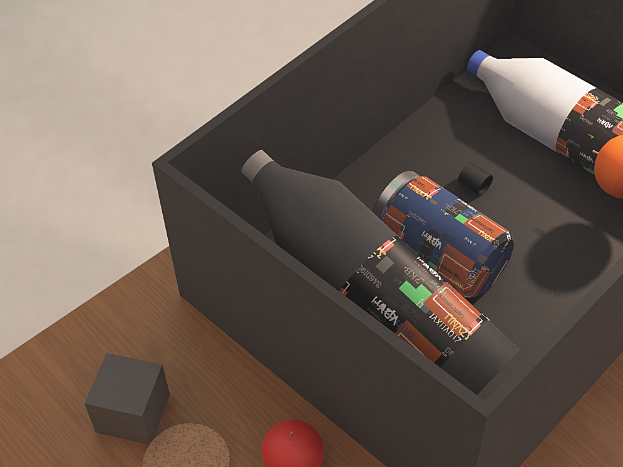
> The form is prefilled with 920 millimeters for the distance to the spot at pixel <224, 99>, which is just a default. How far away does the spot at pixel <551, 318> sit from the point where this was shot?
1160 millimeters
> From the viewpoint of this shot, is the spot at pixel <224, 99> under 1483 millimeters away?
No
